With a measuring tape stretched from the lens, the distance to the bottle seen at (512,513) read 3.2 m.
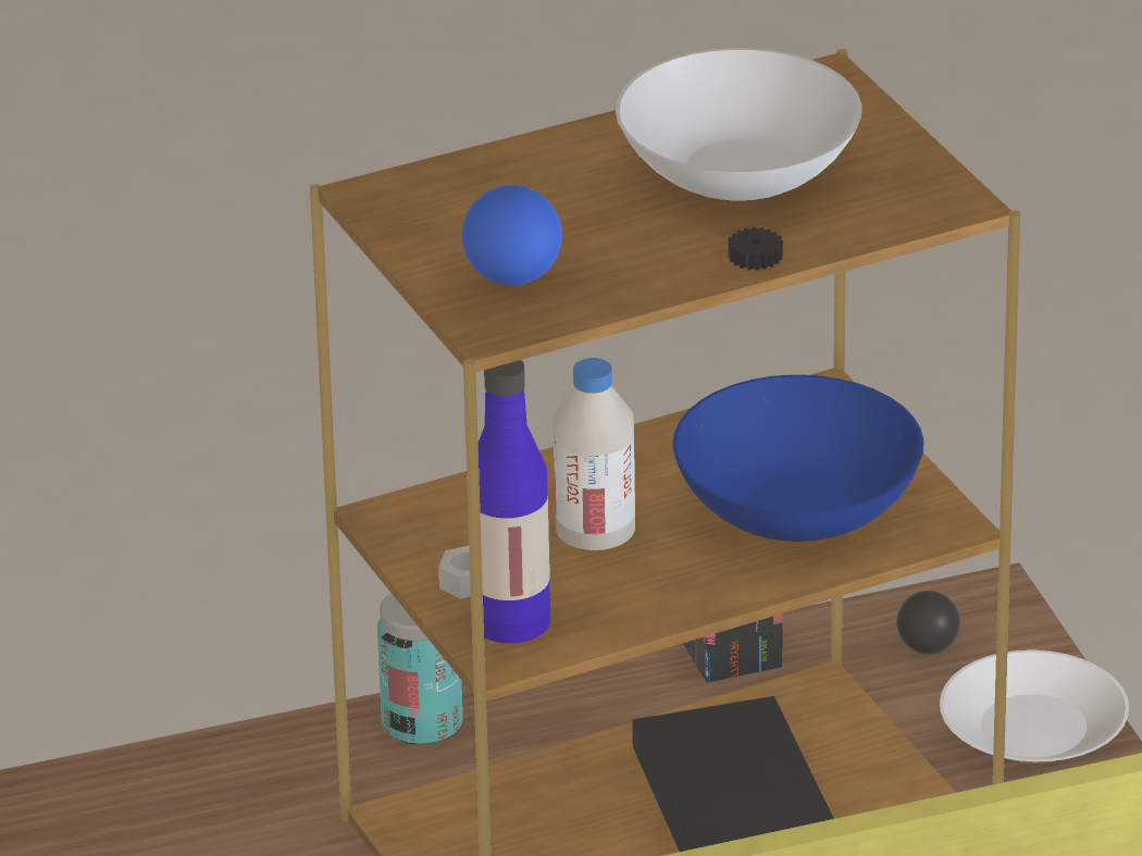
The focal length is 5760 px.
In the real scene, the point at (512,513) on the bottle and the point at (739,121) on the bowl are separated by 0.3 m, point to point.
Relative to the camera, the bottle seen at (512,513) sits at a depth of 3.2 m.
